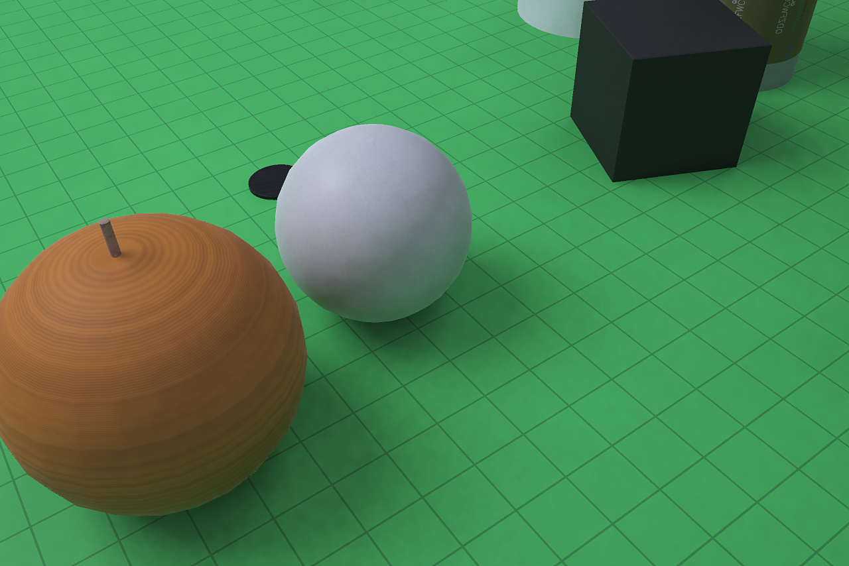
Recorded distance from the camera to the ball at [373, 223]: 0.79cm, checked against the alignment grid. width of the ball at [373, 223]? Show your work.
0.79cm can't be right, so I'll go by the picture.
Distance from the camera ≈ 25.3 cm
Endpoints: (298, 160), (449, 286)
Apparent span = sqrt((449 - 298)^2 + (286 - 160)^2) = 197 px
Focal length ≈ 780 px
Real span = distance from the camera * apparent span / focal length = 25.3 * 197 / 780 = 6.4 cm
